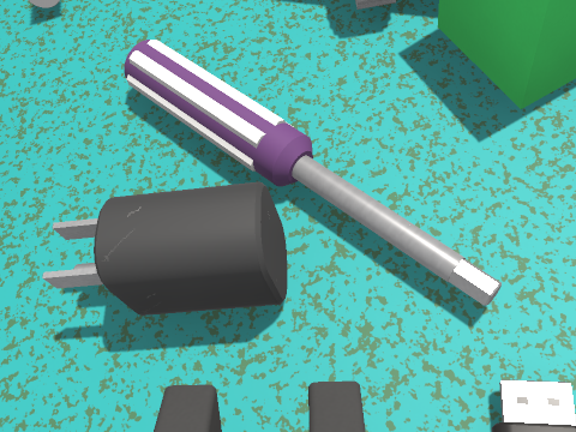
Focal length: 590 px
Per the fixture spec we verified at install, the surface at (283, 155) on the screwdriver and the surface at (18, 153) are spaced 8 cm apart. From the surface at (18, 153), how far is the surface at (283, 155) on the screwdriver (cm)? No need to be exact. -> According to the information above, 8 cm.
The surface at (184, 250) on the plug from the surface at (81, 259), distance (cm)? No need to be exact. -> I get 5 cm.
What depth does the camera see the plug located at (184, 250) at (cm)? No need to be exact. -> That's 11 cm.
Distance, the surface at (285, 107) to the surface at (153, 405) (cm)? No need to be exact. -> I get 8 cm.
